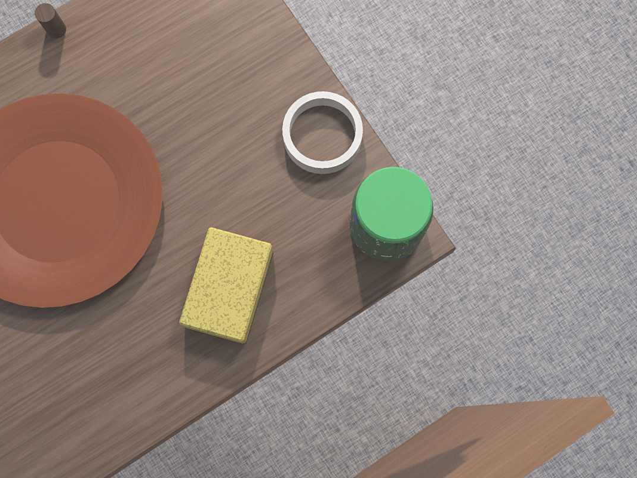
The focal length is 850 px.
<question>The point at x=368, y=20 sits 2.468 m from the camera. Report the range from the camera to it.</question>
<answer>2.468 m.</answer>
